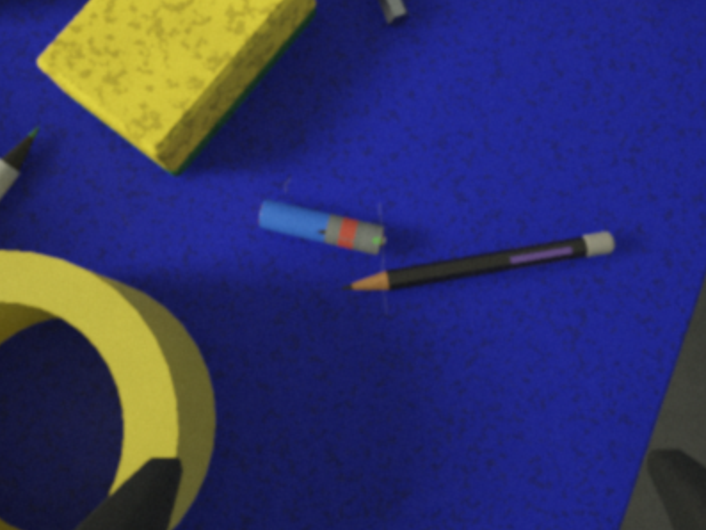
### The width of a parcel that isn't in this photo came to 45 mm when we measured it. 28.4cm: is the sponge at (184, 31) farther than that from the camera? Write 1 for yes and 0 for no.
0

